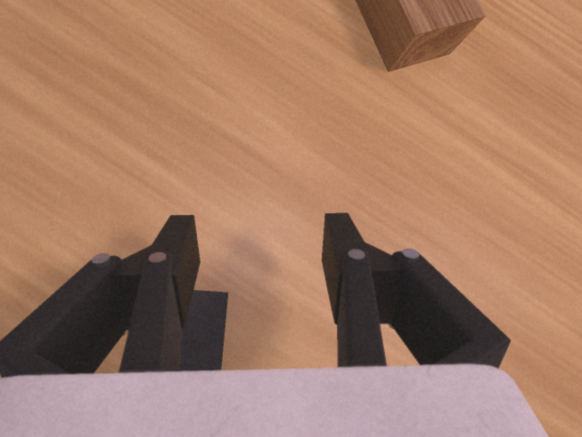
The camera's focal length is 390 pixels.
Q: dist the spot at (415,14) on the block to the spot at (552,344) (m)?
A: 0.169
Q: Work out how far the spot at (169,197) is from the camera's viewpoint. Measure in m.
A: 0.171
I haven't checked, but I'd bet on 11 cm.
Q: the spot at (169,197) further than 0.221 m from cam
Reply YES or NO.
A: NO.
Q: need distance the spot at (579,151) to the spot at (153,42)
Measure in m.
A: 0.231
